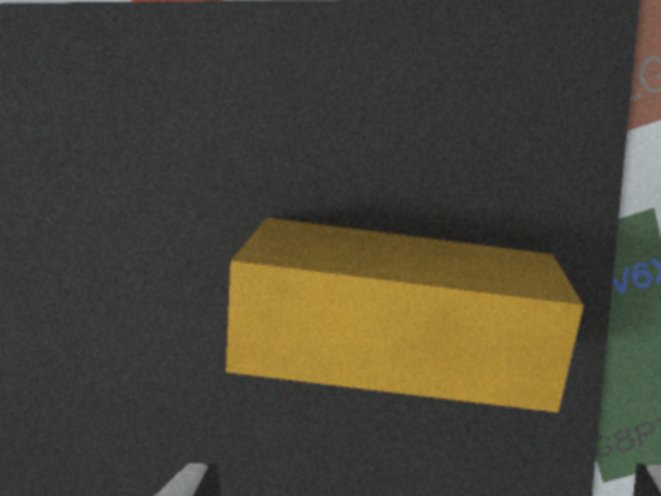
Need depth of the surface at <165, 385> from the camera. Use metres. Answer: 0.296 m or so.
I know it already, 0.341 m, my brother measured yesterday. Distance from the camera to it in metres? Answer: That's 0.341 m.
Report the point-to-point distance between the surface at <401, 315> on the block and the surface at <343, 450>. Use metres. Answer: It comes to 0.125 m.
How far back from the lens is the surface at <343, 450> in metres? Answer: 0.34 m.
